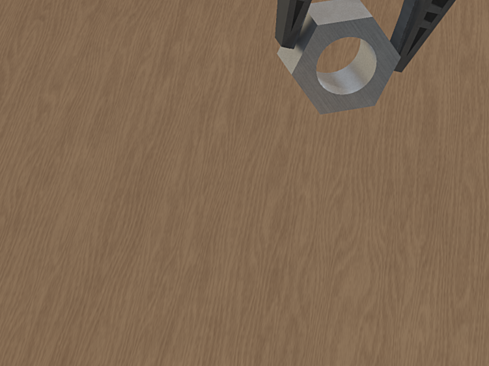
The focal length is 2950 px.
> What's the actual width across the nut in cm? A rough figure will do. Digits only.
3
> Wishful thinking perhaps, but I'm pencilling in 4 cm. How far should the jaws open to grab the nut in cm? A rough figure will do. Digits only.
3
